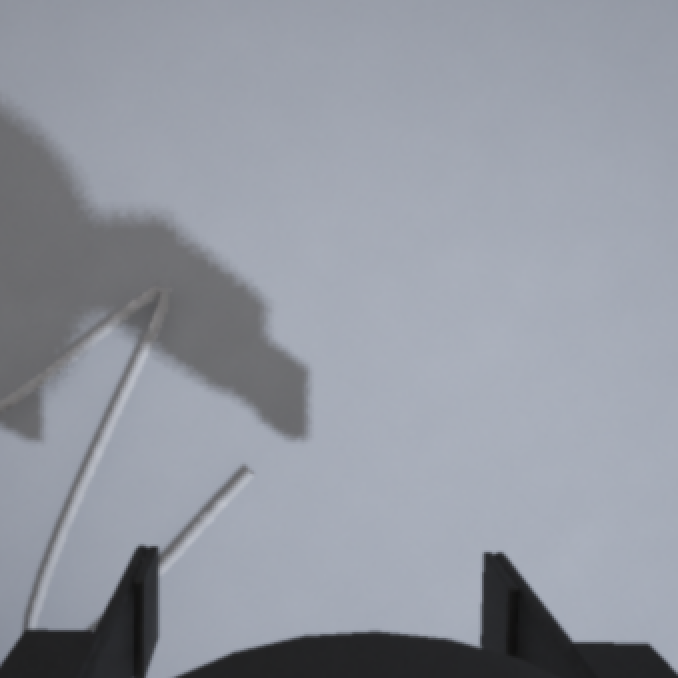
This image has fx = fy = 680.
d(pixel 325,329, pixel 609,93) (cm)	12.5
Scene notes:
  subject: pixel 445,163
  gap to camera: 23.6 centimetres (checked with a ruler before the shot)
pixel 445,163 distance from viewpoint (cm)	23.6
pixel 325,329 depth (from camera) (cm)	23.7
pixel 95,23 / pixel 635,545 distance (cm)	25.9
